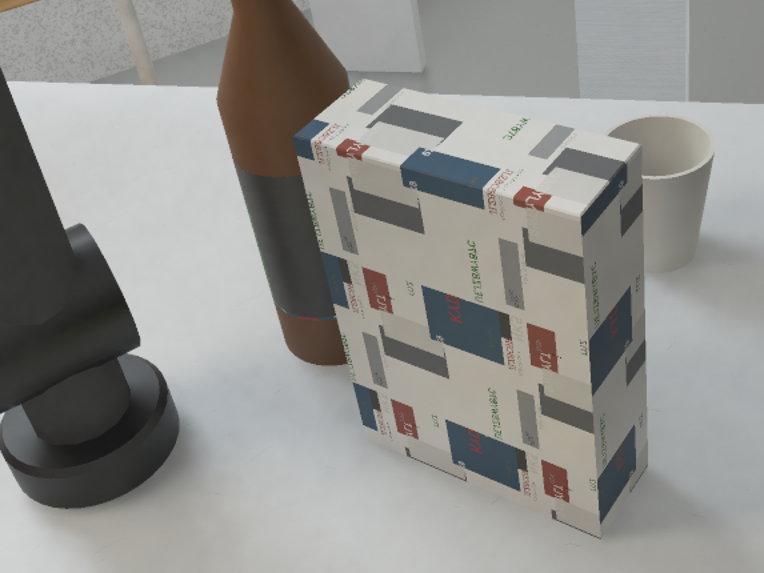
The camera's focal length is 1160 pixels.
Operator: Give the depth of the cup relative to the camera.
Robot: 723 millimetres
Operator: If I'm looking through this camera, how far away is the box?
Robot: 546 millimetres
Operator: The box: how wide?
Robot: 166 millimetres
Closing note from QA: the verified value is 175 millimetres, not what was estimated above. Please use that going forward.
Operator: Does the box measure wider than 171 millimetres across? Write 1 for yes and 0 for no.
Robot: 1
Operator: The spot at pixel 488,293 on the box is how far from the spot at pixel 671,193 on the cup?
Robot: 236 millimetres
